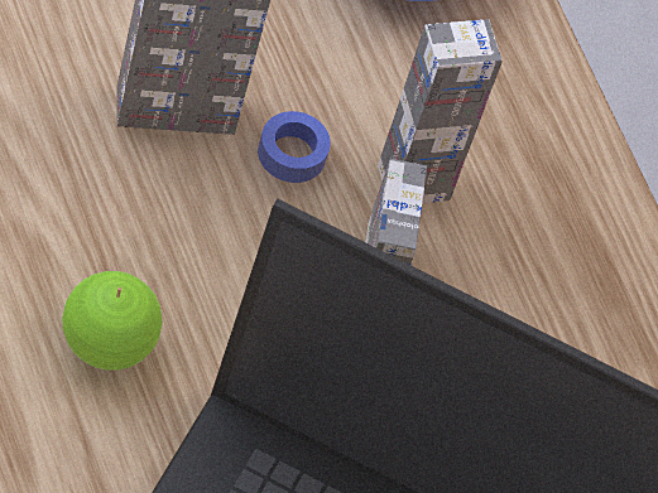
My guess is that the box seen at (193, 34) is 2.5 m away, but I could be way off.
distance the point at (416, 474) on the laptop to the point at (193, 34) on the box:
0.4 m
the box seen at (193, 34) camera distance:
2.3 m
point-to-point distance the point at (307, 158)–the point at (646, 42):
1.2 m
